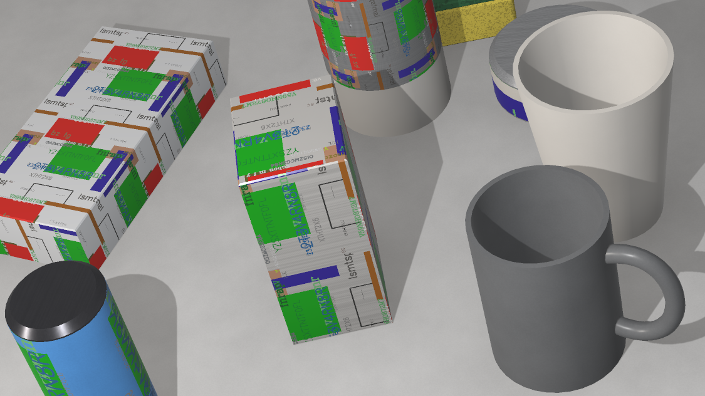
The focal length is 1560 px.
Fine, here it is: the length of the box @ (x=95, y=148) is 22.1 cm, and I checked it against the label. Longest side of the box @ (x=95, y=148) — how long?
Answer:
22.1 cm
